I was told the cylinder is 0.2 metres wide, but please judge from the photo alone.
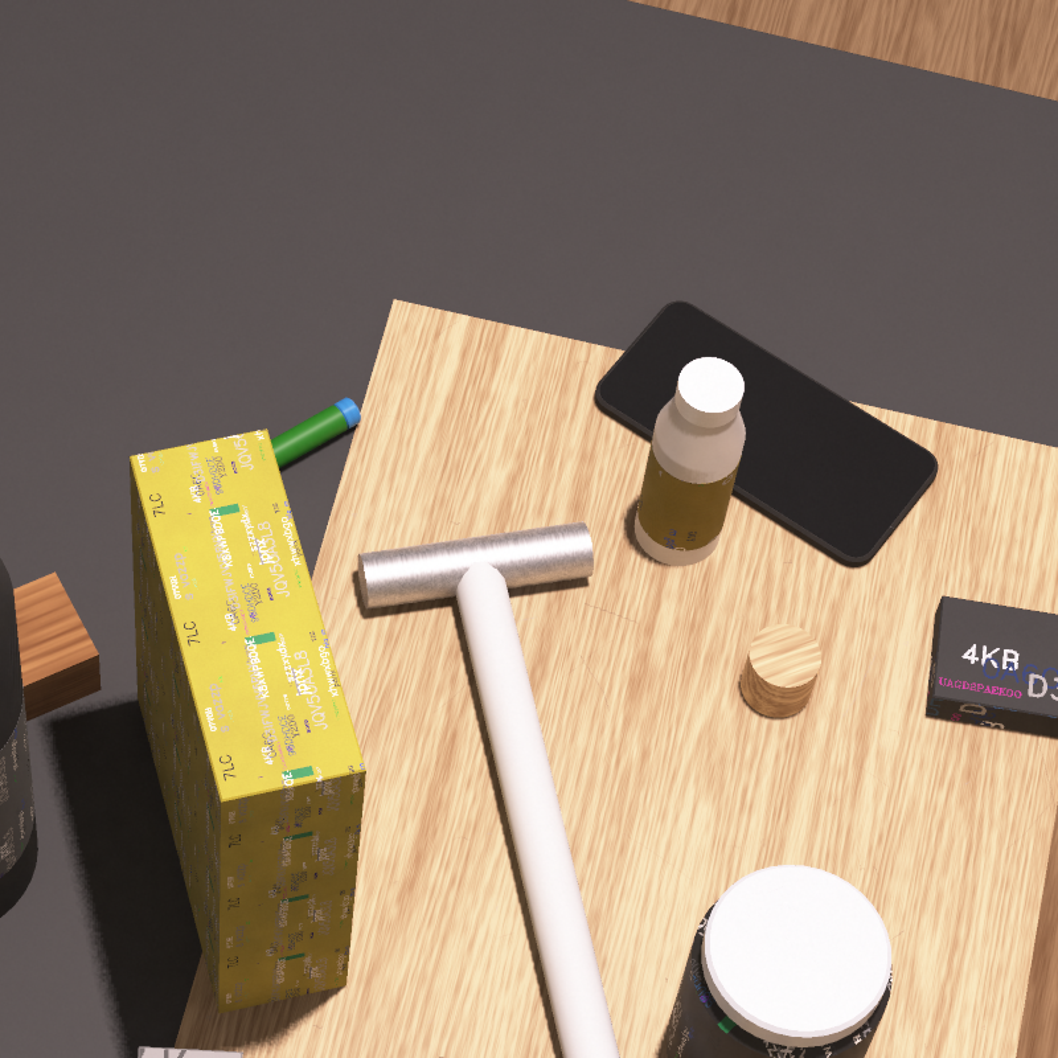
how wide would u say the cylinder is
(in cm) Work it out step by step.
Depth ≈ 162.4 cm
Opposite edges: (746, 660), (815, 681)
Apparent size = √((815 − 746)² + (681 − 660)²) = 72 px
Focal length ≈ 3480 px
Real size = depth × apparent size / focal length = 162.4 × 72 / 3480 = 3.4 cm
